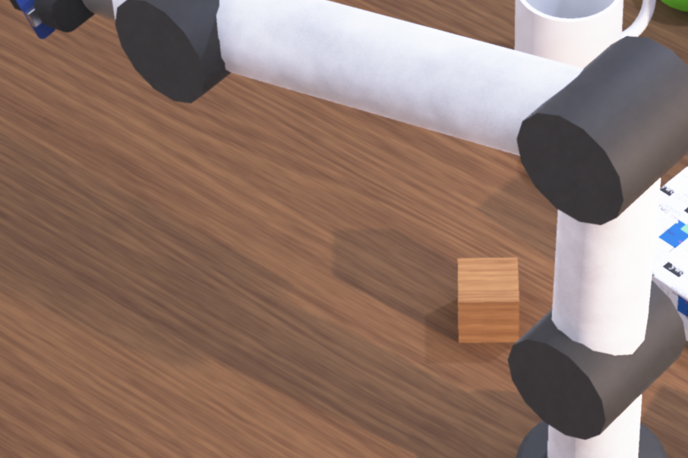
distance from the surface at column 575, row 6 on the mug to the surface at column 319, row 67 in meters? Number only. 0.5
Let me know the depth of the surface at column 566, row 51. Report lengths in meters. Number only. 2.15
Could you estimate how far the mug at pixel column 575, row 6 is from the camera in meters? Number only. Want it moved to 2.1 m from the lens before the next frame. 2.22
